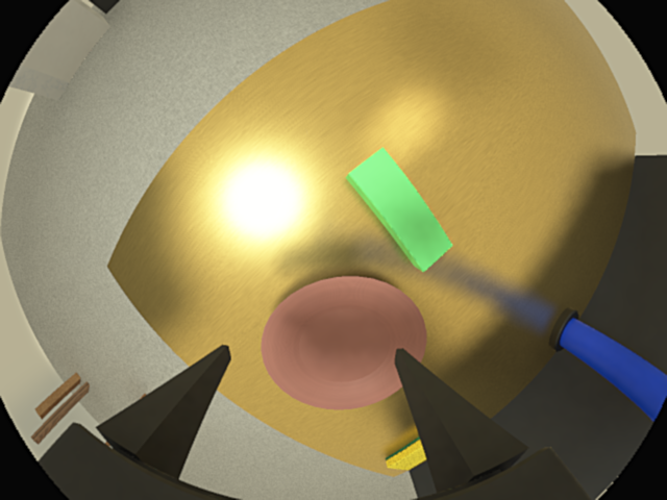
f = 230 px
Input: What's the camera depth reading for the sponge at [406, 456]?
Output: approx. 10.3 inches
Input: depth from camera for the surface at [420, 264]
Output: approx. 7.7 inches
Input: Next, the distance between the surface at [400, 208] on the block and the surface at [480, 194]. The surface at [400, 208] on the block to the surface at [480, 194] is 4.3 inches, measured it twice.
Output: 4.3 inches
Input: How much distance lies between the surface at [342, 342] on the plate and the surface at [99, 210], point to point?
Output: approx. 63 inches
